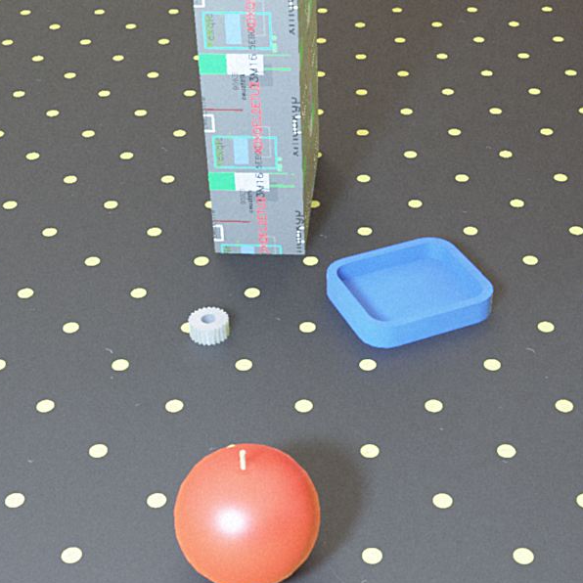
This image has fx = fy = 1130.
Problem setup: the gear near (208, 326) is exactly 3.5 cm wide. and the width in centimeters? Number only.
3.5
